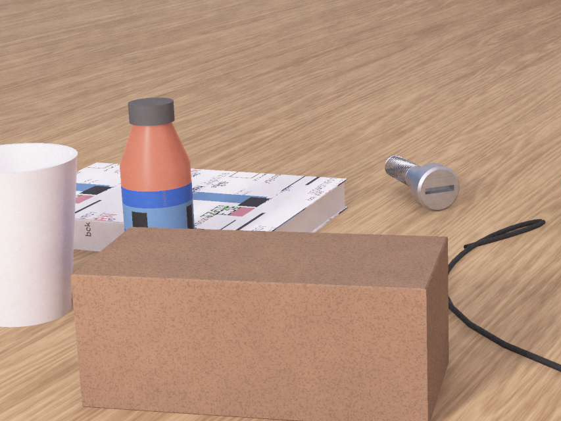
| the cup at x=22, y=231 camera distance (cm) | 81.9 |
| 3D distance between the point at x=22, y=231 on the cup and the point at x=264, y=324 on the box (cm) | 21.6 |
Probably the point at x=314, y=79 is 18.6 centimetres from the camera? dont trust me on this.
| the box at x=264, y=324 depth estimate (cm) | 67.5 |
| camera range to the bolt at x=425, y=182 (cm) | 105 |
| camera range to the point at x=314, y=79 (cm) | 168.2 |
